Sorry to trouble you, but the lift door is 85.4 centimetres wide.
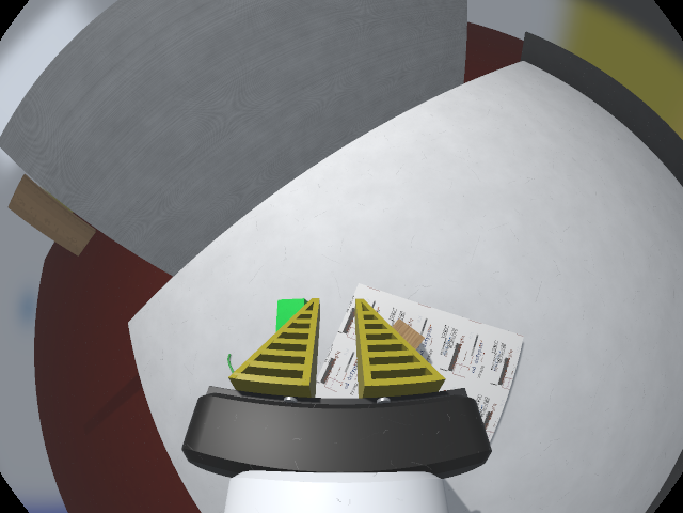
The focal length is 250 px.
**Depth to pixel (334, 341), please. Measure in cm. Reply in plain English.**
The range from the camera to pixel (334, 341) is 29.3 centimetres.

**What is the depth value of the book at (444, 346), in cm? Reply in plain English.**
The depth of the book at (444, 346) is 26.2 centimetres.

